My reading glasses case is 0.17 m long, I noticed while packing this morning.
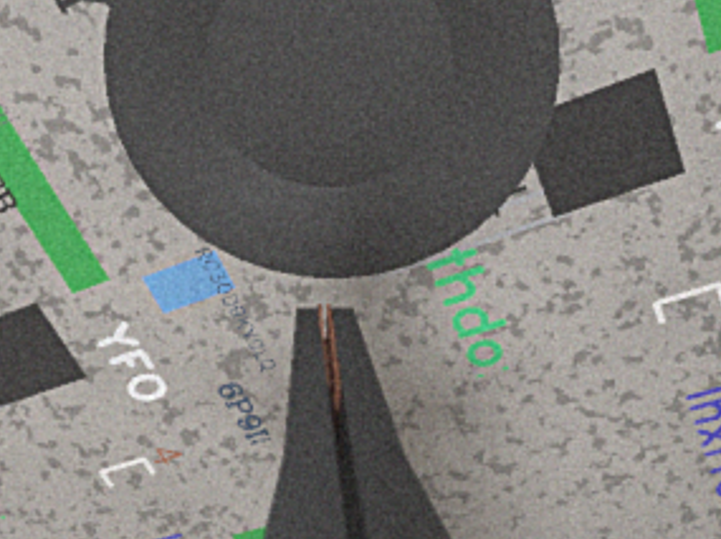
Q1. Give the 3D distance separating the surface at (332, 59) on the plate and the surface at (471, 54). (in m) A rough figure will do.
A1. 0.05

